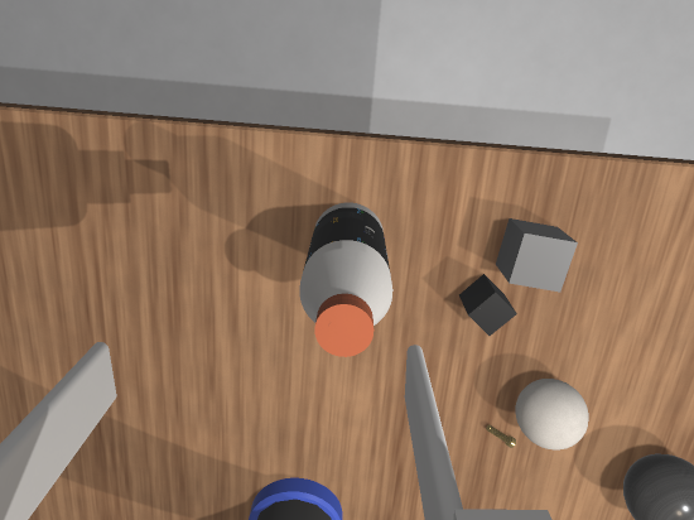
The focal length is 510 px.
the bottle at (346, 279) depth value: 27.9 centimeters
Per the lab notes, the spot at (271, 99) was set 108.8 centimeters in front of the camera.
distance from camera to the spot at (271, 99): 108.8 centimeters
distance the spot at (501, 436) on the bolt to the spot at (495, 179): 23.3 centimeters
